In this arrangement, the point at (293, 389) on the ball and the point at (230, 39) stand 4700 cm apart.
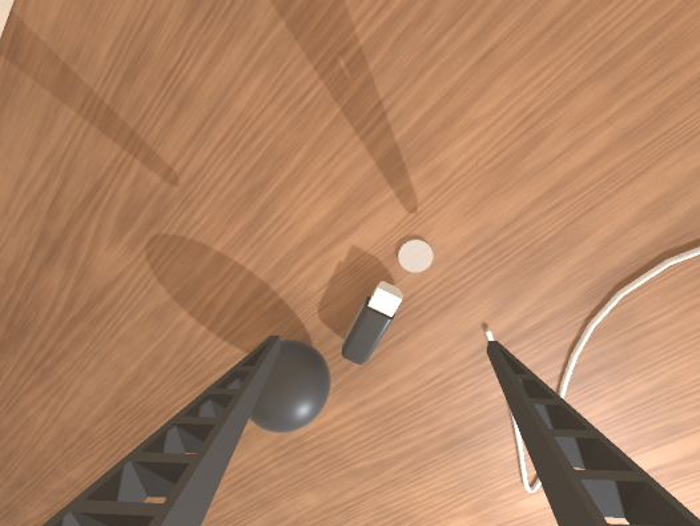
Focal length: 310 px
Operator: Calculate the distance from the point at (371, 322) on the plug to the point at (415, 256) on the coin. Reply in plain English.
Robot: The distance is about 4.8 cm.
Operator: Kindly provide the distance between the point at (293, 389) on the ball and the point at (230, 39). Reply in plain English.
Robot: I think there's been a mix-up: it looks like 18.2 cm, not 4700 cm.
